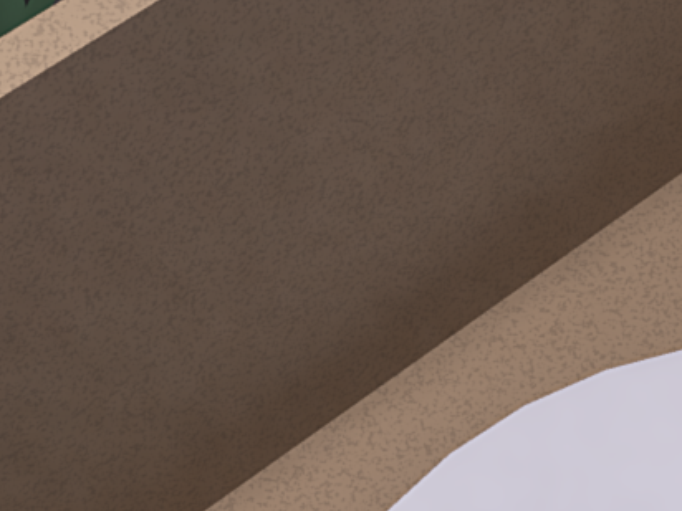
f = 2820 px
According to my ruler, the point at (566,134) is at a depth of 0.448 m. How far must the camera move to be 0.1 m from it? 0.348 m
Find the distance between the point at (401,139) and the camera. 0.416 m
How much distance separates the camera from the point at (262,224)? 0.407 m
